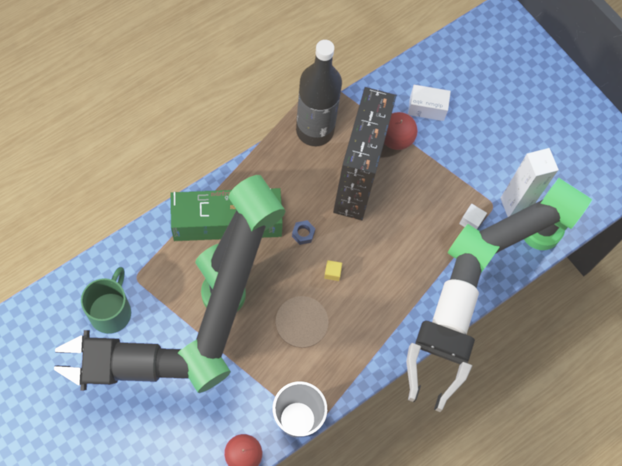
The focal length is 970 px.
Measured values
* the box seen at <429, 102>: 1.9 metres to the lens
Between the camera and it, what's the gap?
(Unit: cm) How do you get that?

Depth = 190.0 cm (from the question)
There's nothing to calculate: the depth is 190.0 cm.
